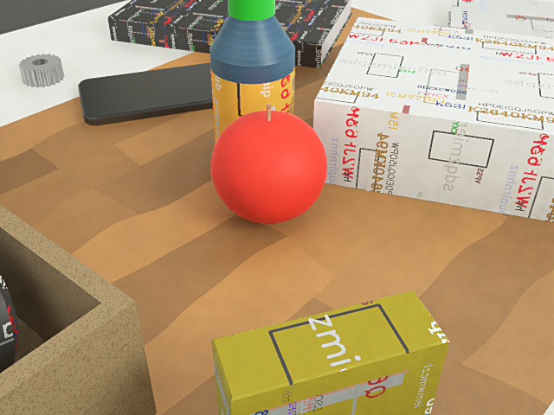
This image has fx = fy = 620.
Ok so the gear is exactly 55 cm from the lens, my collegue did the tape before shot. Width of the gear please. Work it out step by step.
Depth ≈ 55.0 cm (your figure)
Edges: (22, 75), (61, 65)
Apparent span = √((61 − 22)² + (75 − 65)²) = 40 px
Real span = depth × apparent span / focal length = 55.0 × 40 / 620 = 3.5 cm
